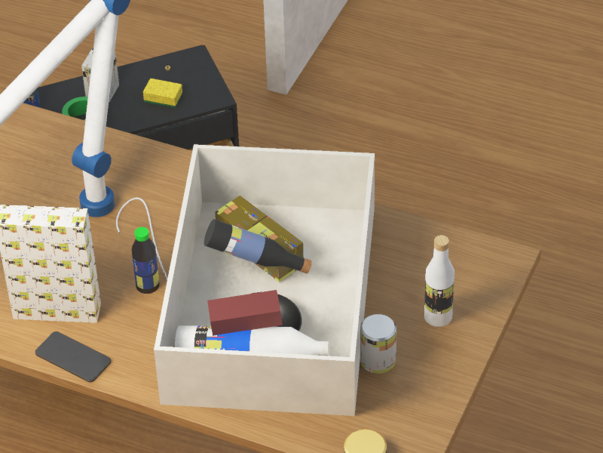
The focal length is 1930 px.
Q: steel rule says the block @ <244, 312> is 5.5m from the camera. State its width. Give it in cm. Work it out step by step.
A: Distance from the camera ≈ 550.0 cm (your figure)
Opposite edges: (242, 295), (247, 330)
Apparent span = √((247 - 242)² + (330 - 295)²) = 35 px
Physical span = distance from the camera · apparent span / focal length = 550.0 · 35 / 1930 = 10.0 cm
